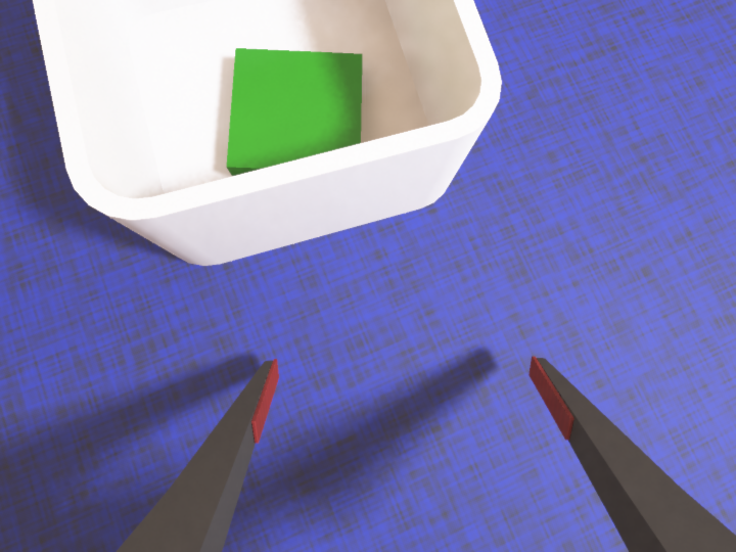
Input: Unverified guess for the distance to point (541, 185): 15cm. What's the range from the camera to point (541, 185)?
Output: Around 16.3cm.
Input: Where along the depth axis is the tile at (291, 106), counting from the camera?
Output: The tile at (291, 106) sits about 15.1cm away.
